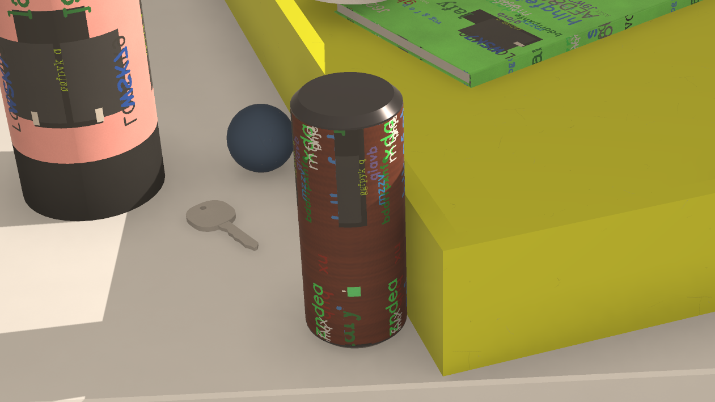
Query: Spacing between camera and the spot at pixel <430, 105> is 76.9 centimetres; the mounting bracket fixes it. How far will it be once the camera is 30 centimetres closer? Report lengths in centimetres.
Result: 46.9
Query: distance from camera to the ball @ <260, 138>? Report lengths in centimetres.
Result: 68.9
